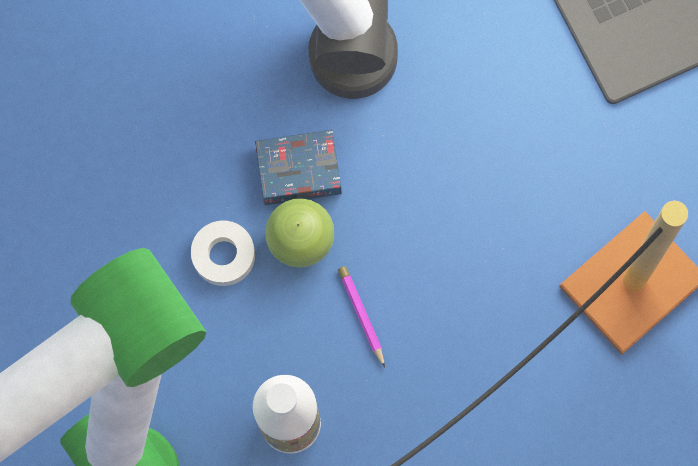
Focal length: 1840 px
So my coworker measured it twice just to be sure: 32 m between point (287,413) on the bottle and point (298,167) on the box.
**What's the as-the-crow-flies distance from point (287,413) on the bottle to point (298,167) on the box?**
About 32 centimeters, going by the photo. Is 32 m a typo?

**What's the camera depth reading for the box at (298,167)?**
203 centimeters

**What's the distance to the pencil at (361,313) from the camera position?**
201 centimeters

